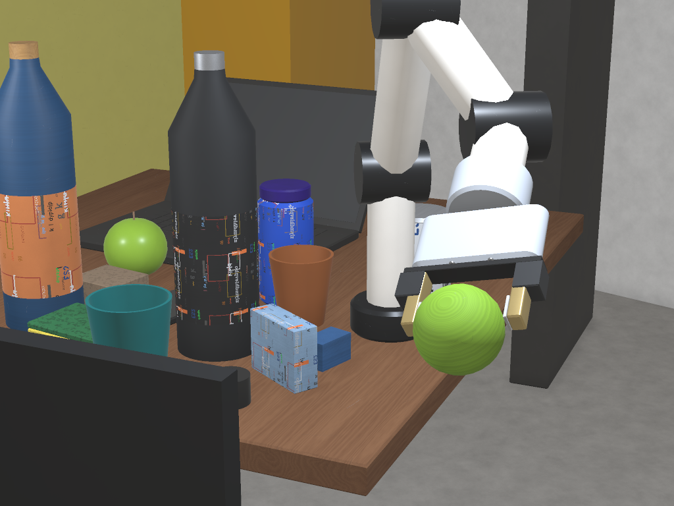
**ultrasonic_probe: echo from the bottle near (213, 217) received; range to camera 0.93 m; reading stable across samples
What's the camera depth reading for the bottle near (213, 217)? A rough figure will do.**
0.93 m

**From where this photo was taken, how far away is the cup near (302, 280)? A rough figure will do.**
1.02 m

